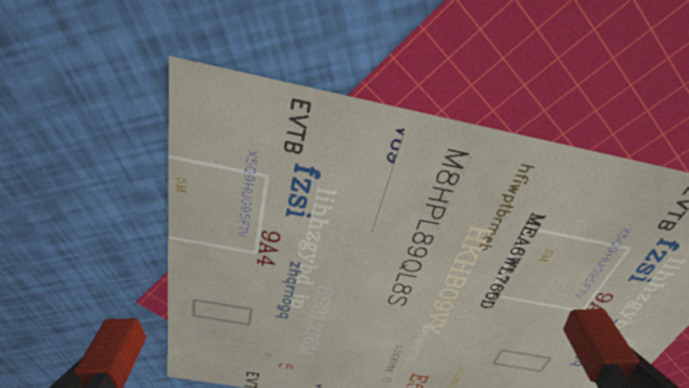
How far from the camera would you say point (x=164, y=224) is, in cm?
20.9
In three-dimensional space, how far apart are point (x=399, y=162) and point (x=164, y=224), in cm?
12.1
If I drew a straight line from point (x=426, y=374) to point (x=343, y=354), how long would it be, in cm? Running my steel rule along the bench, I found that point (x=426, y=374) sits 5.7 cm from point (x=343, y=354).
5.7
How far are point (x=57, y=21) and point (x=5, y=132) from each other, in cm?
6
